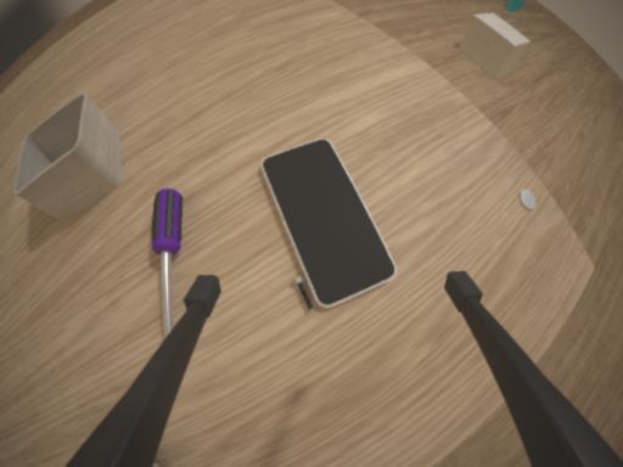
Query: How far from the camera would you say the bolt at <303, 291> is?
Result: 213 mm
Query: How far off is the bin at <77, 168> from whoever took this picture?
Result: 196 mm
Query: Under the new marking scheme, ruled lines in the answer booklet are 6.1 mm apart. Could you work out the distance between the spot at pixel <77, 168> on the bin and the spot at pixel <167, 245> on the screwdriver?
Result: 127 mm
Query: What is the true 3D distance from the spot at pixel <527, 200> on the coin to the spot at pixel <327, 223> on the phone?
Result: 224 mm
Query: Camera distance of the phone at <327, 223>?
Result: 228 mm
